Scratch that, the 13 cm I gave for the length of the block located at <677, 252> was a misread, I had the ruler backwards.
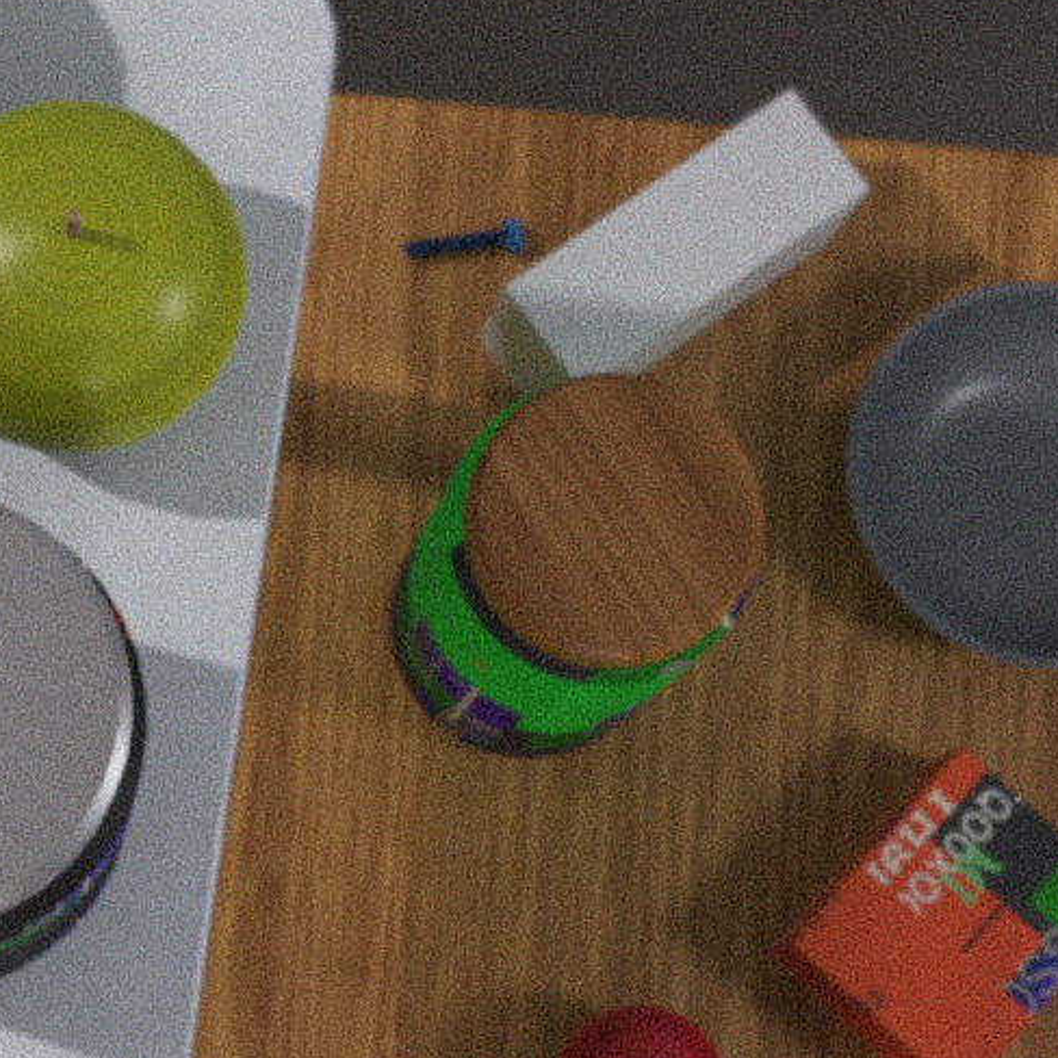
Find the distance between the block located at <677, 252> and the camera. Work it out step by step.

Actual size ≈ 10.2 cm
Endpoints: (506, 374), (836, 147)
Apparent size = √((836 - 506)² + (374 - 147)²) = 401 px
Focal length ≈ 3480 px
Distance from the camera = focal length × actual size / apparent size = 3480 × 10.2 / 401 = 88.5 cm
